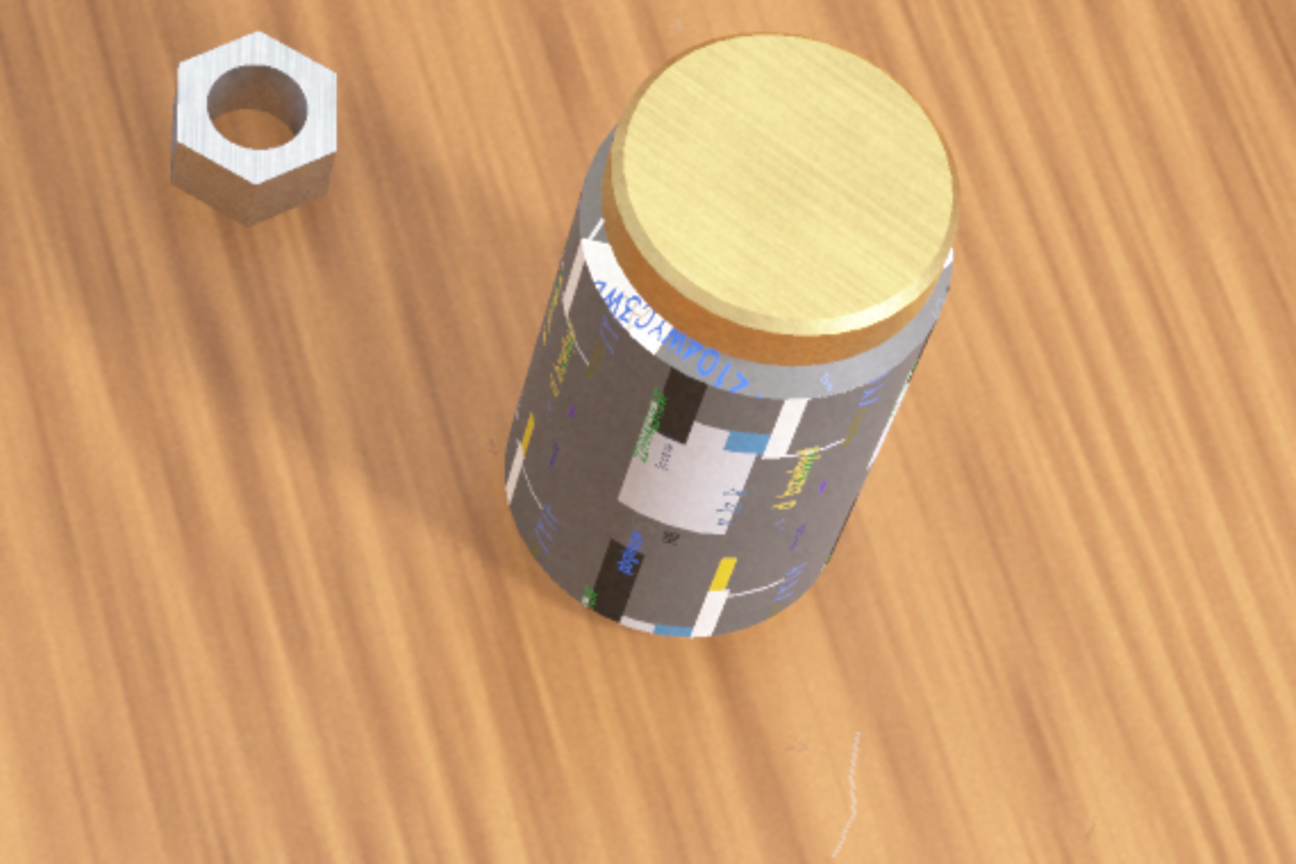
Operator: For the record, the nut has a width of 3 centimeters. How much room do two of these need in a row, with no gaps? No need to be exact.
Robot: It works out to 6 centimeters.
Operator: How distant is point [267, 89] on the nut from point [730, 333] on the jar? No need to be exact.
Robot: It comes to 16 centimeters.
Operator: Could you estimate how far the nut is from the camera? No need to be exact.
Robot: Depth: 84 centimeters.
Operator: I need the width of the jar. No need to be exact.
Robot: 6 centimeters
